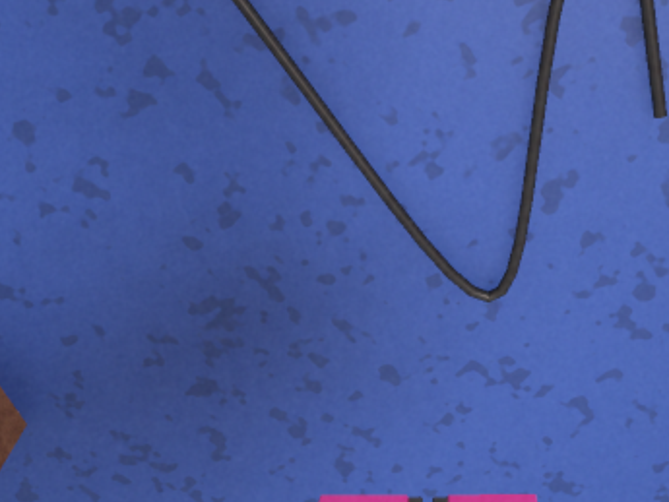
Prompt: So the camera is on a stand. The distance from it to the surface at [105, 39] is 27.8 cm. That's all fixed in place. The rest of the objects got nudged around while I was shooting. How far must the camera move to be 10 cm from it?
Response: 17.8 cm

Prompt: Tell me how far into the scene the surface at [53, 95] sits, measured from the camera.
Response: 28.8 cm

